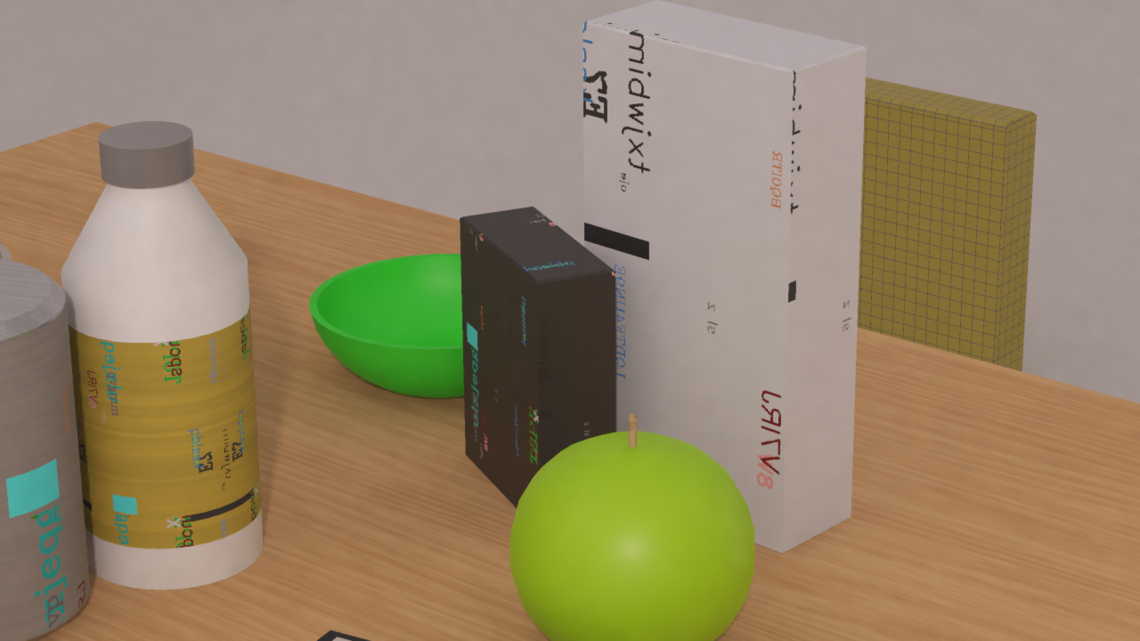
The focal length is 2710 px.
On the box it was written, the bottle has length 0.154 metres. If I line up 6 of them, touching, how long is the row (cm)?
92.4 cm
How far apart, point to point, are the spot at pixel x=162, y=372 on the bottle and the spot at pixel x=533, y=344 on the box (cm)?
12.5 cm
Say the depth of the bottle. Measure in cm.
86.5 cm
